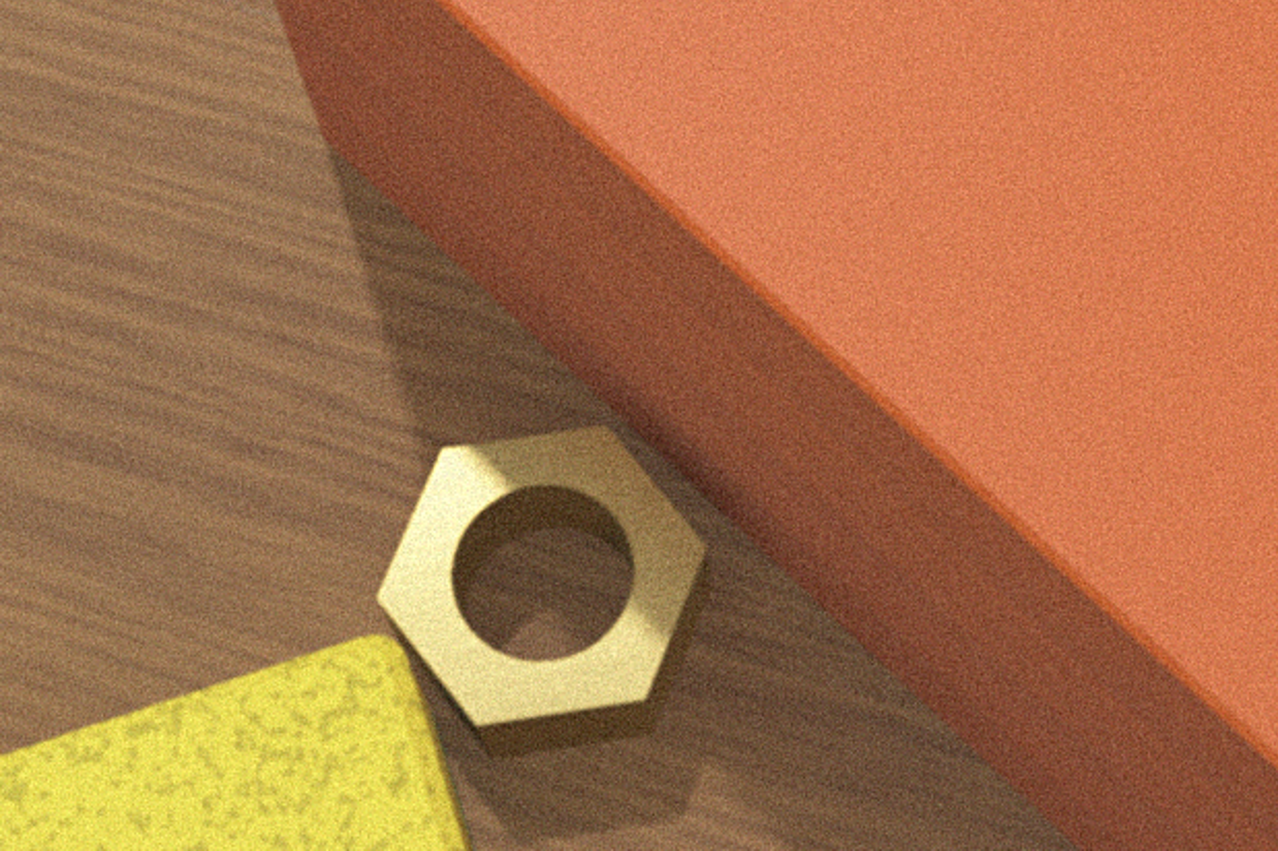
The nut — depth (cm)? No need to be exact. 40
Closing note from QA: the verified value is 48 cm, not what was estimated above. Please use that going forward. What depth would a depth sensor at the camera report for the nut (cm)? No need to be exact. 48
